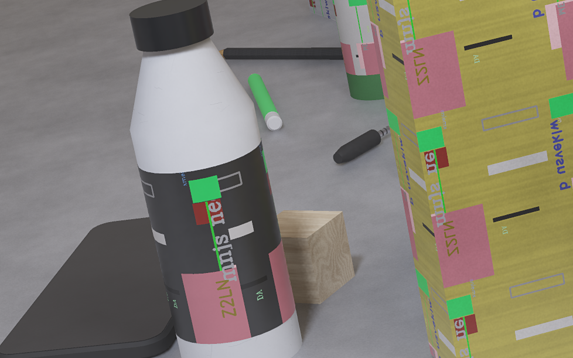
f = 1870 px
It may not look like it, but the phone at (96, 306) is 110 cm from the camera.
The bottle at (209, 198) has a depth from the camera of 95.9 cm.
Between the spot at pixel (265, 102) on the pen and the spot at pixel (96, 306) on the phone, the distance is 39.3 cm.
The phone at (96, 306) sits 110 cm from the camera.
